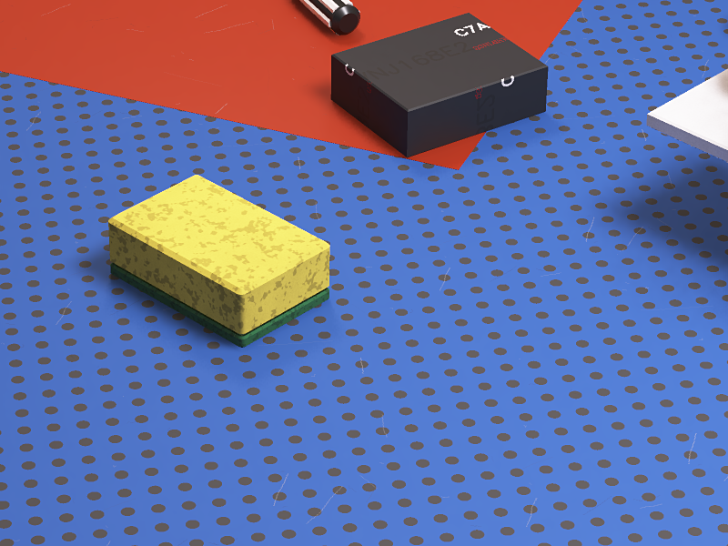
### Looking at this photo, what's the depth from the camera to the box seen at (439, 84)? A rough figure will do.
Around 137cm.

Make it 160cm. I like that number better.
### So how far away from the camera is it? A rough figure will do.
137cm from the camera.

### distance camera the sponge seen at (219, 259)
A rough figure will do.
Maybe 122cm.

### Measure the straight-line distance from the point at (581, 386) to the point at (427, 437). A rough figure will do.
I get 8cm.

